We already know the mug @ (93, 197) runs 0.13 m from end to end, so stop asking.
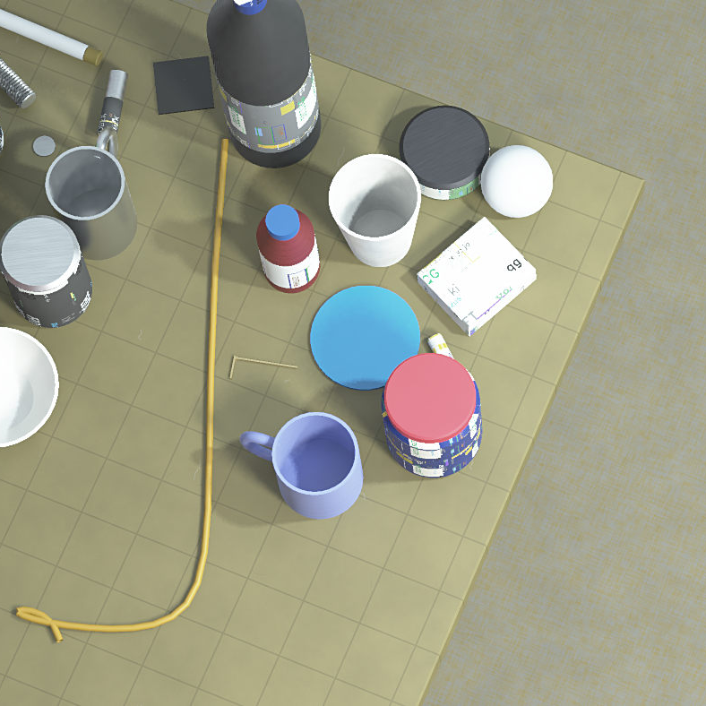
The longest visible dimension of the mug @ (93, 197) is 0.13 m.
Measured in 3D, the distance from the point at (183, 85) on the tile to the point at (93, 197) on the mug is 0.16 m.
